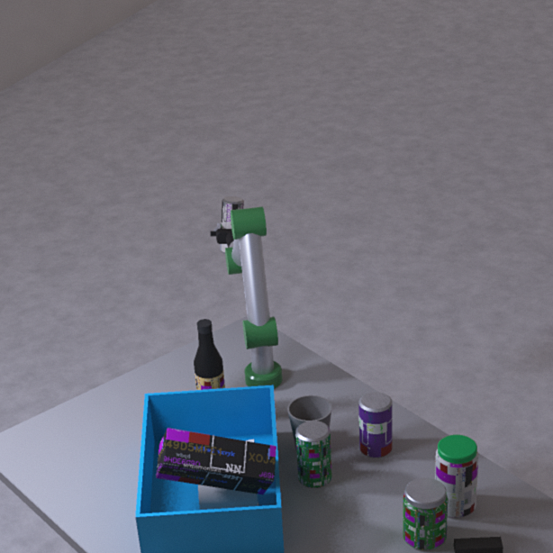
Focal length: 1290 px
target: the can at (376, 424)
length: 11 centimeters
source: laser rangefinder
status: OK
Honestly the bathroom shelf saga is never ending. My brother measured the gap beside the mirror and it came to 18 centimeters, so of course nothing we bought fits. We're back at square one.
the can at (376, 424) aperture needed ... 5 centimeters
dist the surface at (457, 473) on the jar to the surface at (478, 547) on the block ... 11 centimeters
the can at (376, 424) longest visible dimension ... 11 centimeters
